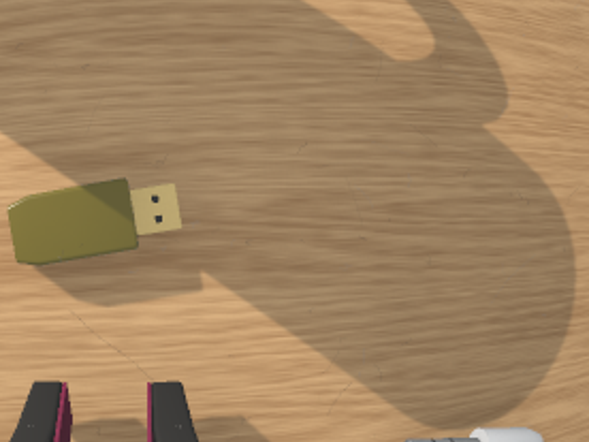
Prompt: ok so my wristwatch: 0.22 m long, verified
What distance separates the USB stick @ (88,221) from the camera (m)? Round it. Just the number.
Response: 0.12

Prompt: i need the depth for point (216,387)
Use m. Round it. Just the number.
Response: 0.14

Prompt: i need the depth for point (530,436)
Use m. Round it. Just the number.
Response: 0.16

